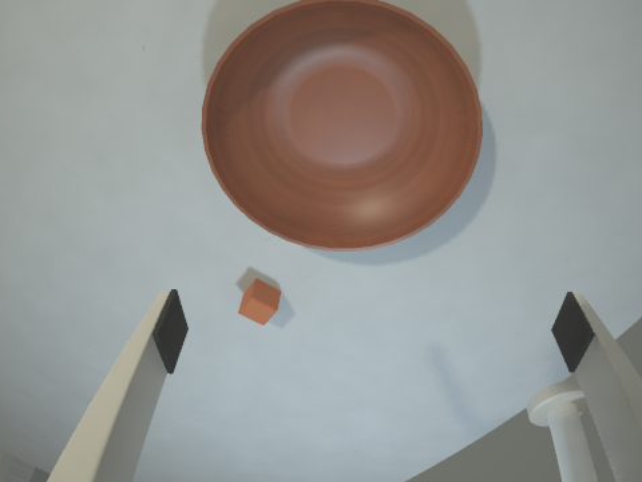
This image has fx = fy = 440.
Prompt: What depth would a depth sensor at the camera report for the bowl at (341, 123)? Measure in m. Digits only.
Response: 0.292

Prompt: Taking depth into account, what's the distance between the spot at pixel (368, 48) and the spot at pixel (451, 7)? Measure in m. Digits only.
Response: 0.06

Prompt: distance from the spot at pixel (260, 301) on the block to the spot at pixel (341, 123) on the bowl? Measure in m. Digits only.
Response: 0.171

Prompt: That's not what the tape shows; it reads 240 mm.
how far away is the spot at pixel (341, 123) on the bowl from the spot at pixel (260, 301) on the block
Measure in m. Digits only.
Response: 0.24

